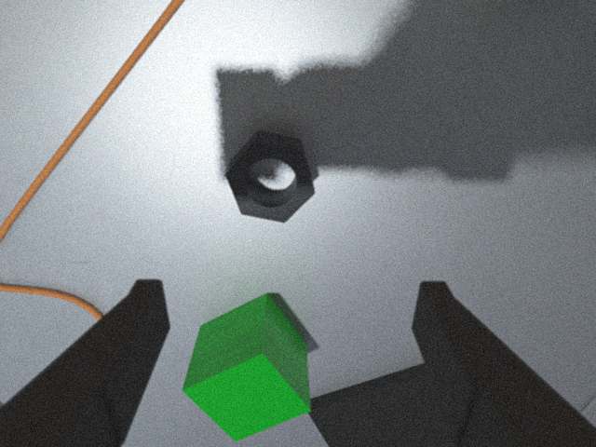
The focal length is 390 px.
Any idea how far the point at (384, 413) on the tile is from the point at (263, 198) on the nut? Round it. roughly 7 in
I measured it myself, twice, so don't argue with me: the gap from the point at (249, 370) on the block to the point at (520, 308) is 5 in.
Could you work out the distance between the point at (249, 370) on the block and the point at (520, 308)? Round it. 5 in
